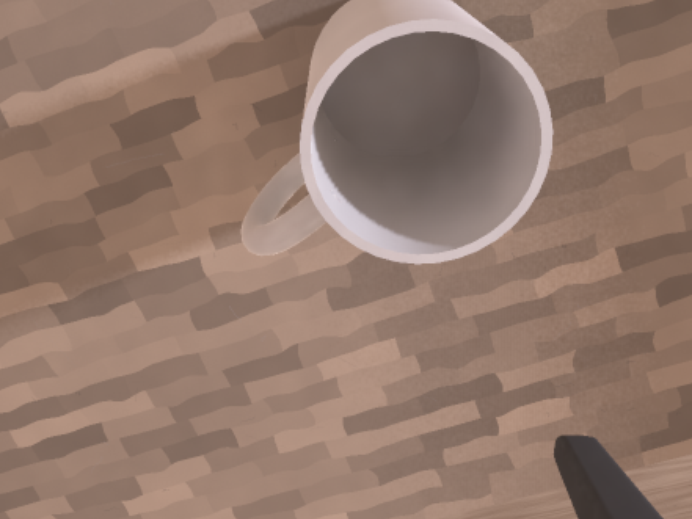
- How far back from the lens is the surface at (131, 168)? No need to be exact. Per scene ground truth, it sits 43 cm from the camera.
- 43 cm.
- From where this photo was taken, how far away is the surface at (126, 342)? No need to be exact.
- Around 47 cm.
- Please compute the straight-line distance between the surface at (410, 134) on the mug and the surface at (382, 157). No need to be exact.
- Around 2 cm.
